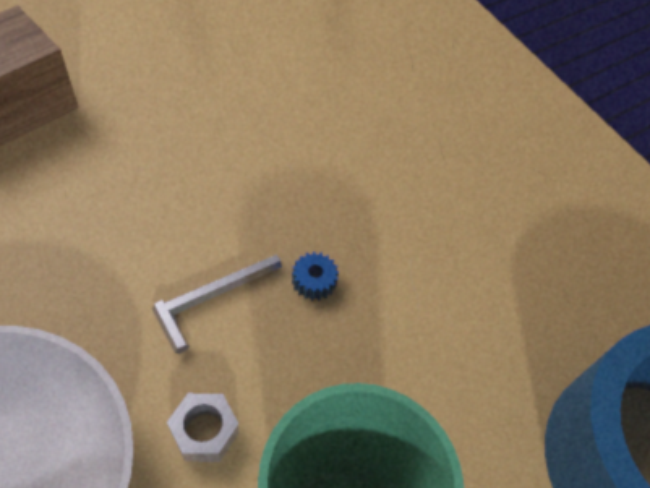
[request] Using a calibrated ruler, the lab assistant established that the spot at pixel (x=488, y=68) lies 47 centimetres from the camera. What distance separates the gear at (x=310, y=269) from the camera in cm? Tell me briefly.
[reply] That's 35.8 centimeters.
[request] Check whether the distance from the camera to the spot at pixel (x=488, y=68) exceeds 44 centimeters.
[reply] Yes
